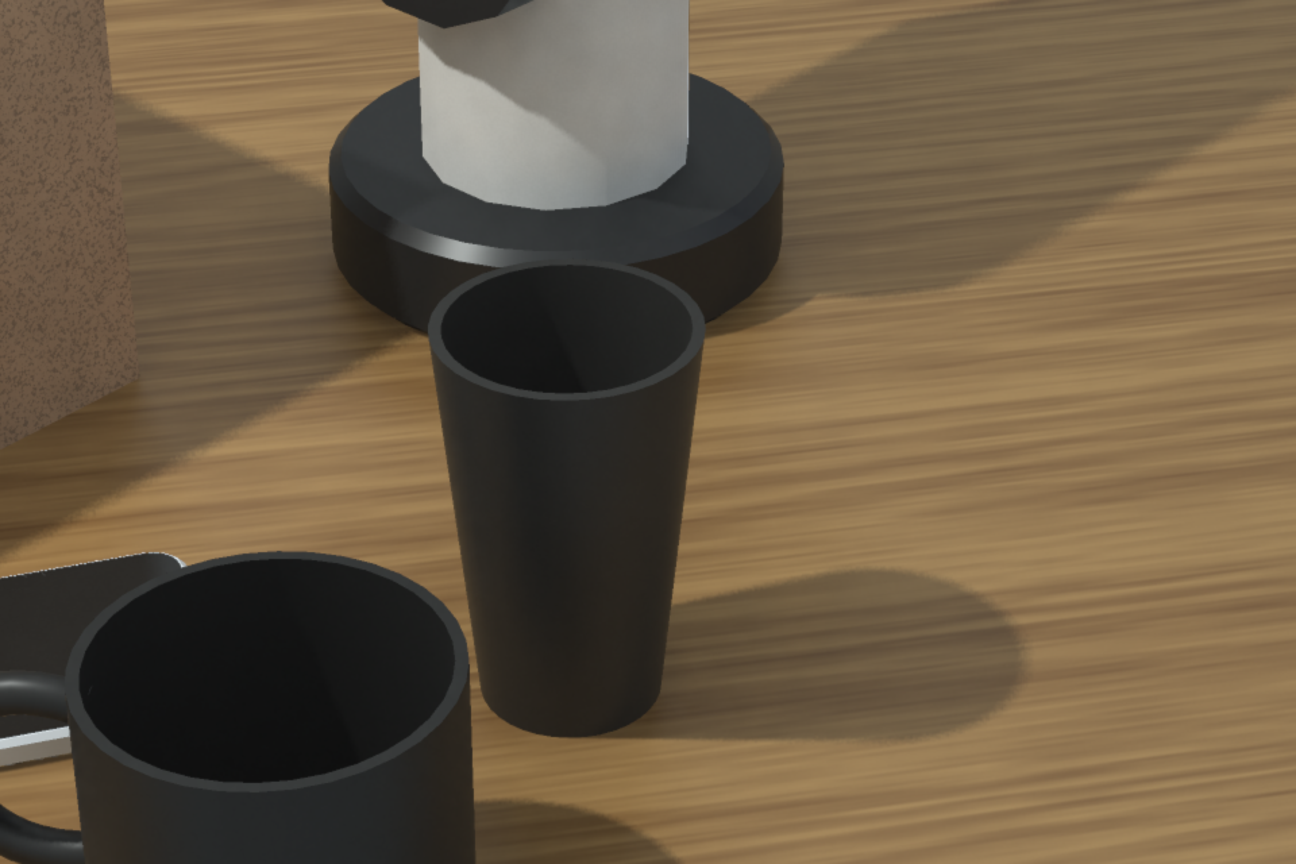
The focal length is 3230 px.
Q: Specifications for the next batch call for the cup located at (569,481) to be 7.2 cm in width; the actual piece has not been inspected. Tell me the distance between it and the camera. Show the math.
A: True size ~ 5.6 cm
Edge pixels: (450, 483), (681, 511)
Size in pixels = sqrt((681 - 450)**2 + (511 - 483)**2) = 233 px
Distance = focal length * true size / size in pixels = 3230 * 5.6 / 233 = 77.6 cm
